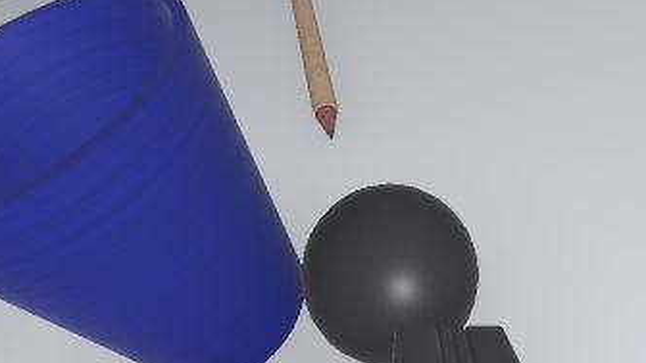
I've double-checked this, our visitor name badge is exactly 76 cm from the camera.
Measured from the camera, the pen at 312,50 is 23.4 cm away.
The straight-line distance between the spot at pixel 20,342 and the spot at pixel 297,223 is 9.5 cm.
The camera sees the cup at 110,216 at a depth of 10.3 cm.
